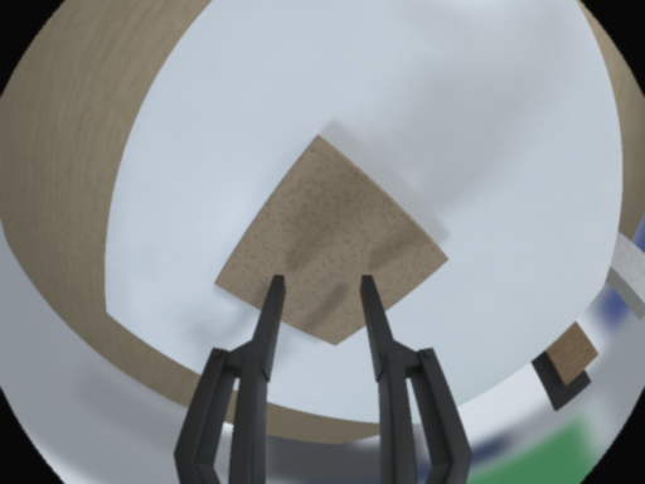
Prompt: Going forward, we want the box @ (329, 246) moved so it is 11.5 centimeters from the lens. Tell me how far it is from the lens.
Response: 12.9 centimeters

